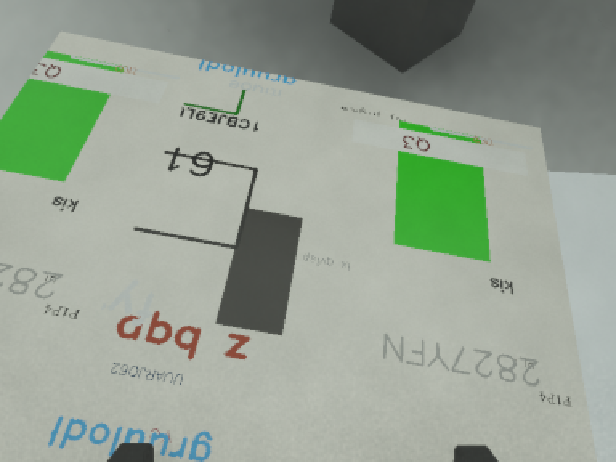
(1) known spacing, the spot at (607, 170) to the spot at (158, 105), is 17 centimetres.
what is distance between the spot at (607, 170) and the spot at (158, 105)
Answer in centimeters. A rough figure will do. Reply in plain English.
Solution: Between the spot at (607, 170) and the spot at (158, 105), the distance is 17 centimetres.
